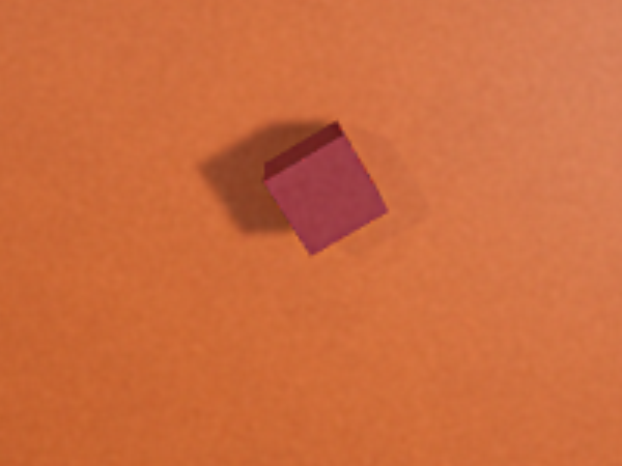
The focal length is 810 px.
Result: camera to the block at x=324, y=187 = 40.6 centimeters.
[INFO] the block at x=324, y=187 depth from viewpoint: 40.6 centimeters
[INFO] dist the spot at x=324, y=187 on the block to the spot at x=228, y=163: 6.9 centimeters
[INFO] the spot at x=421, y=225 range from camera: 46.2 centimeters
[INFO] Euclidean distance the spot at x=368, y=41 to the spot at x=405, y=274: 13.4 centimeters
